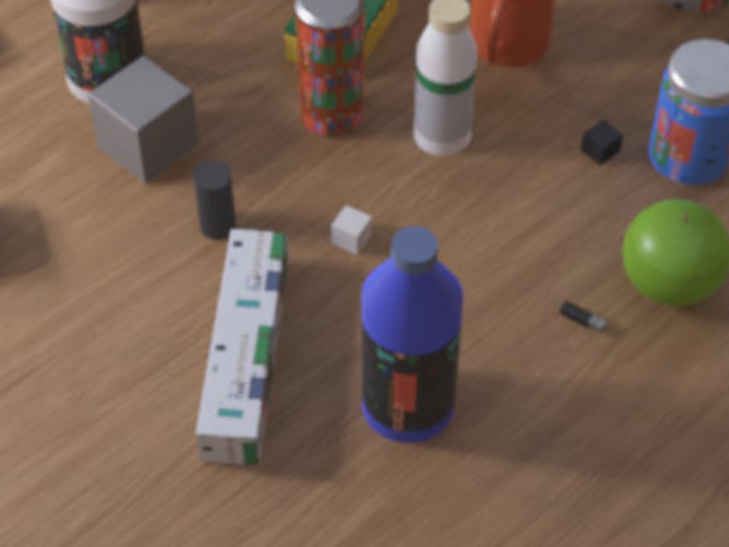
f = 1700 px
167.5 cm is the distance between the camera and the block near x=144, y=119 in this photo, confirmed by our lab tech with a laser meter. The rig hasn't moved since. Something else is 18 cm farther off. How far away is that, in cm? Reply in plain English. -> Going by the figure you gave, it's 185.5 cm.
